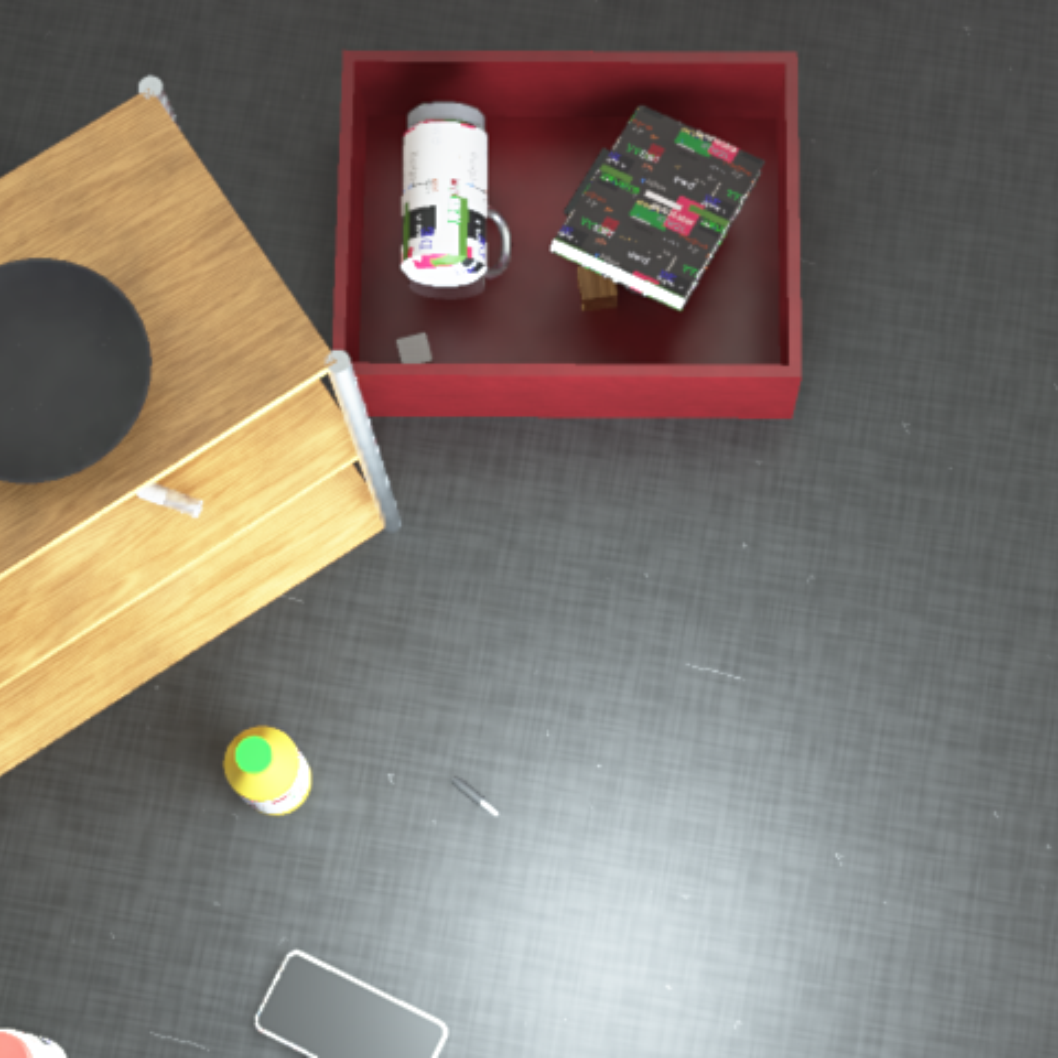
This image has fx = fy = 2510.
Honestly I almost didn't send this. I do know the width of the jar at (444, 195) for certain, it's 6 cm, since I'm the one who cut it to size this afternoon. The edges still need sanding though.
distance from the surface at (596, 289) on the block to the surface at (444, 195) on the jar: 16 cm
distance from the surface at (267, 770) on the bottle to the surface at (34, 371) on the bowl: 37 cm
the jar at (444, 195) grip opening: 6 cm
